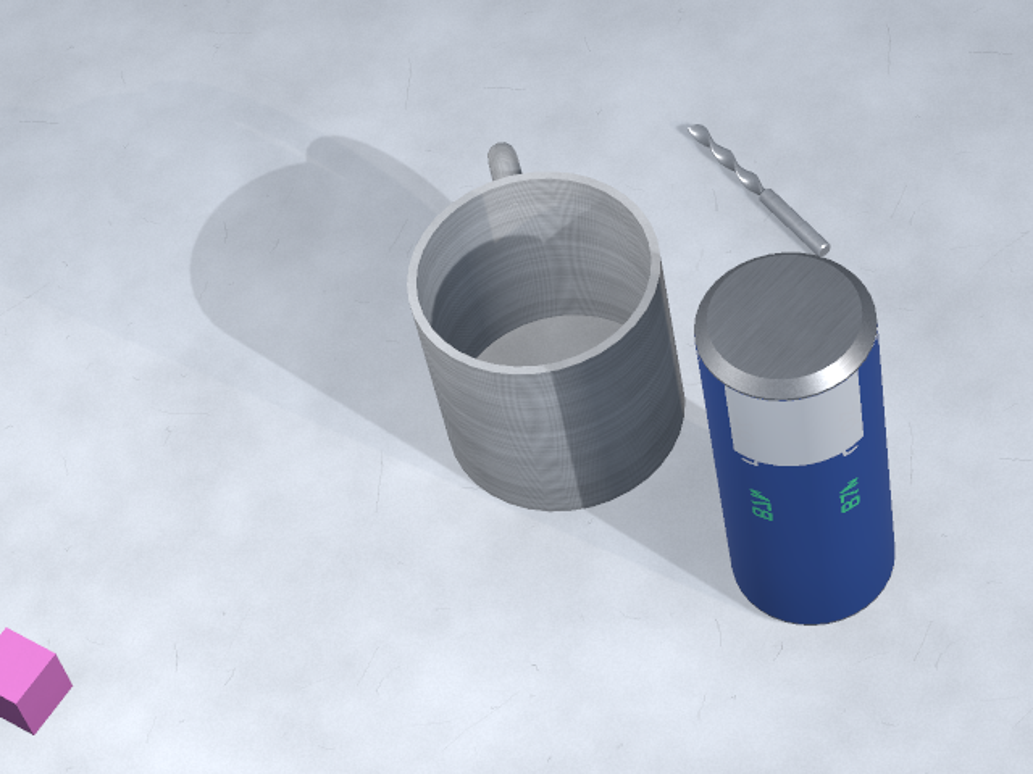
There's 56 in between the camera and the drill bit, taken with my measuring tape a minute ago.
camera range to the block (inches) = 51
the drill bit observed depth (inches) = 56
